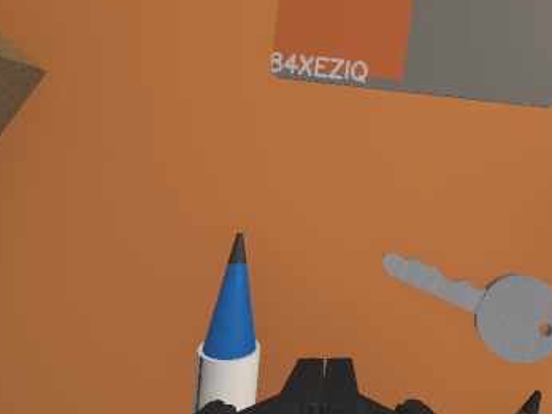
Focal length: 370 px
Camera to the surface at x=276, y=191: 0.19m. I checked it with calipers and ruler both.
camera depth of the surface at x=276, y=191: 0.19m.
